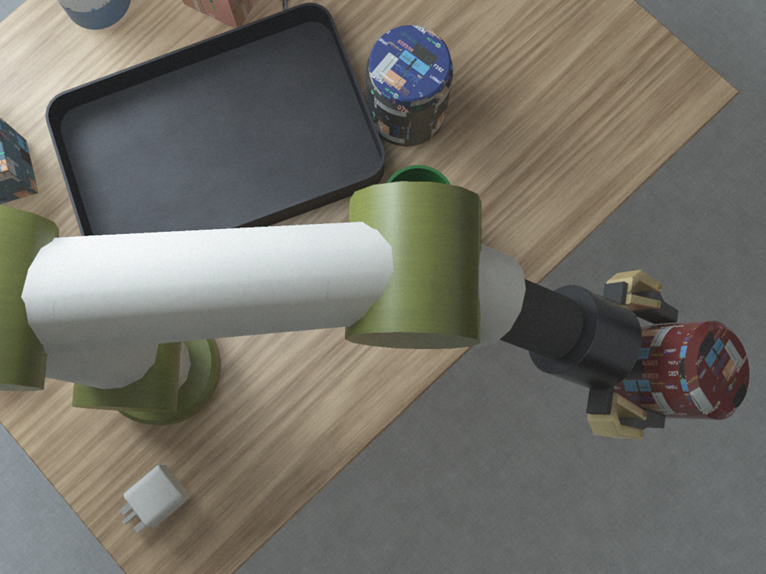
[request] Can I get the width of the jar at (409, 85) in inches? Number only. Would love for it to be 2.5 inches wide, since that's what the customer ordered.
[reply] 3.1
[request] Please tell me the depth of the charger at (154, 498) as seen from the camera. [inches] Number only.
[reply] 33.3
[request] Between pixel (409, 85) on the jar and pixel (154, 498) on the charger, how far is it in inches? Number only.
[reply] 17.9
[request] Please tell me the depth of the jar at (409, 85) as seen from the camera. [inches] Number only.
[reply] 32
